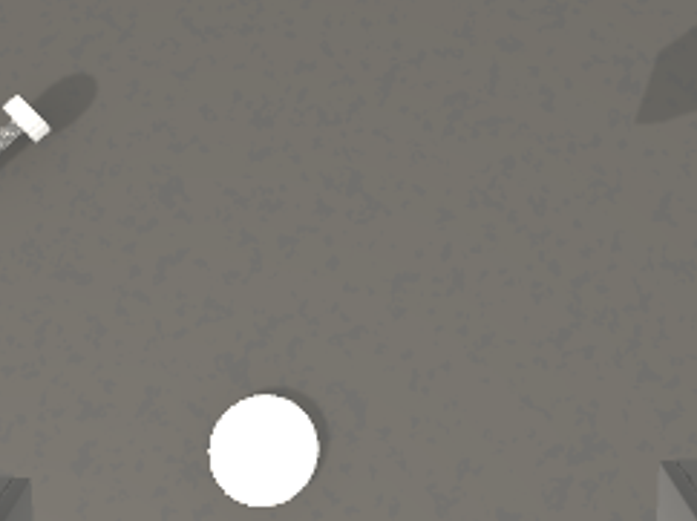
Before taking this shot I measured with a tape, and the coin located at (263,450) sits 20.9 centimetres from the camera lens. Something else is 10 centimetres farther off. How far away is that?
30.9 centimetres
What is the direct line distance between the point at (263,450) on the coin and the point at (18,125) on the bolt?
Approximately 8.1 centimetres
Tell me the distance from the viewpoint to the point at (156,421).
Approximately 21.3 centimetres
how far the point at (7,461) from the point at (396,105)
Approximately 10.2 centimetres
